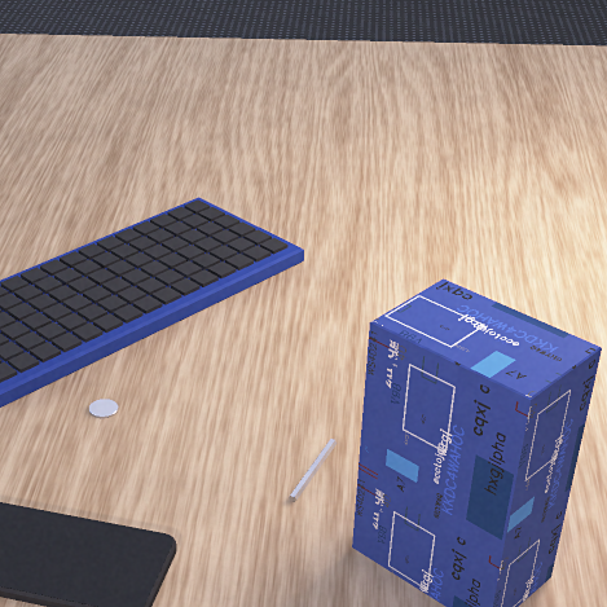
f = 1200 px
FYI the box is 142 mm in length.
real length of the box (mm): 142
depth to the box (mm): 503
